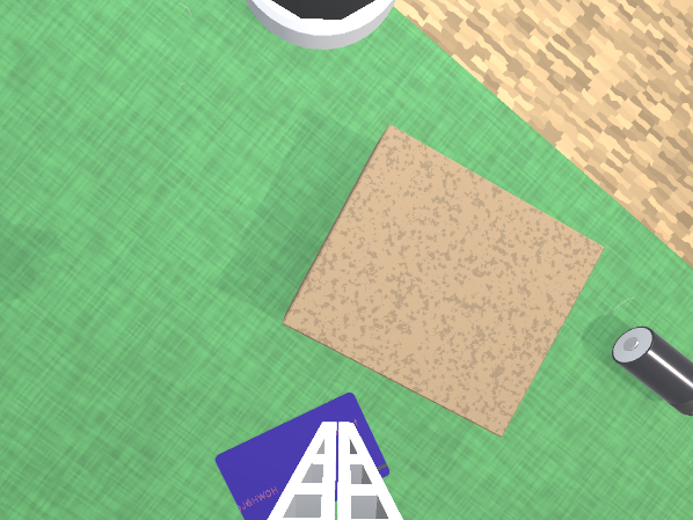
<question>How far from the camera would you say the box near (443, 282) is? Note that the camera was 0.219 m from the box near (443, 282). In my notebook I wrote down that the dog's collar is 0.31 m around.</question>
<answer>According to the information above, 0.219 m.</answer>
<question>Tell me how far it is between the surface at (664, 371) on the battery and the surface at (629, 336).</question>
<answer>0.025 m</answer>
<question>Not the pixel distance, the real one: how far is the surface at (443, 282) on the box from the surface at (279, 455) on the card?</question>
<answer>I get 0.136 m.</answer>
